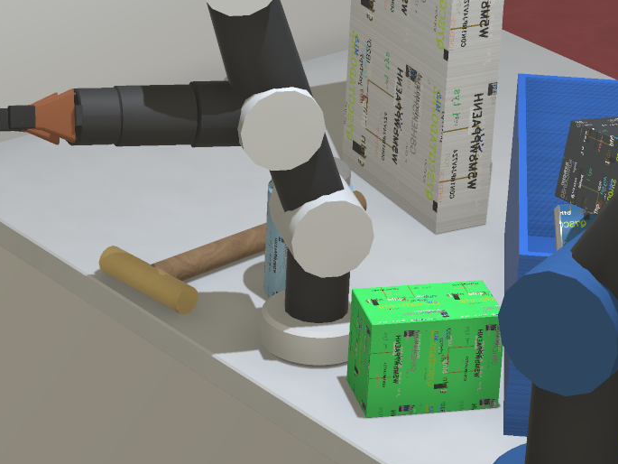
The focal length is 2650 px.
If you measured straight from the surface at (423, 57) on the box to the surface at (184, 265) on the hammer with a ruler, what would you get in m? 0.32 metres
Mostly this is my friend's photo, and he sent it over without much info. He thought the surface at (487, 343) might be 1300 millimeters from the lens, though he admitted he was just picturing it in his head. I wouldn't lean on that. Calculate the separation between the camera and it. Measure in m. 2.26 metres
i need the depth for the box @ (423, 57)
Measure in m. 2.56 metres
